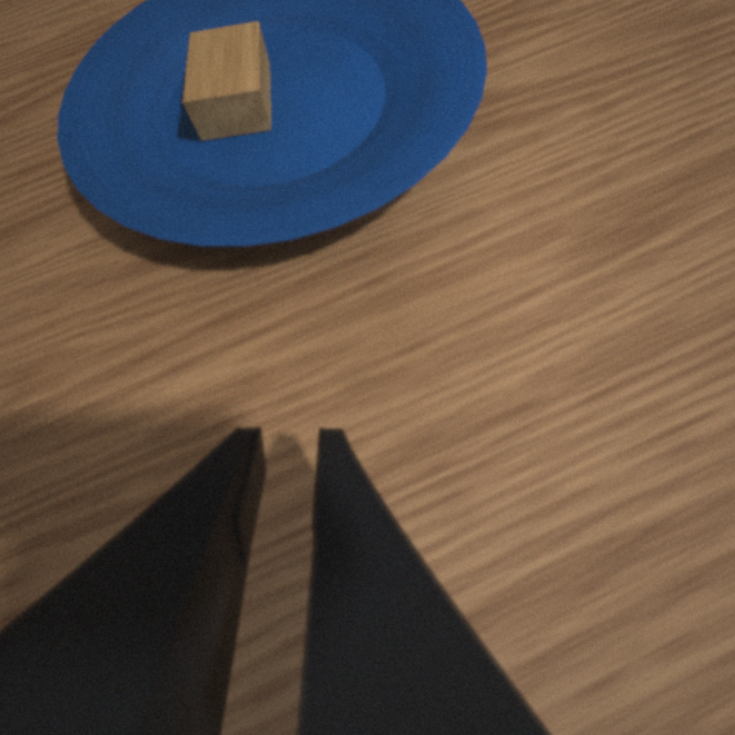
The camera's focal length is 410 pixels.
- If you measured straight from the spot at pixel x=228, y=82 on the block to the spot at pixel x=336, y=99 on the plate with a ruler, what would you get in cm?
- 3.7 cm
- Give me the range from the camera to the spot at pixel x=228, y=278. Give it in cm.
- It's roughly 12 cm from the lens.
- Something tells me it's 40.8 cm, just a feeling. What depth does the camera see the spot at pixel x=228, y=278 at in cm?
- Roughly 12 cm from the viewpoint.
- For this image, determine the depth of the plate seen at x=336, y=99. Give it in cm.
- About 13.8 cm.
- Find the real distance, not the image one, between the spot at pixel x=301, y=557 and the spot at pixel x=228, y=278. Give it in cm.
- Roughly 8 cm.
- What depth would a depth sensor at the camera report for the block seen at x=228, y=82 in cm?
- Roughly 12.2 cm.
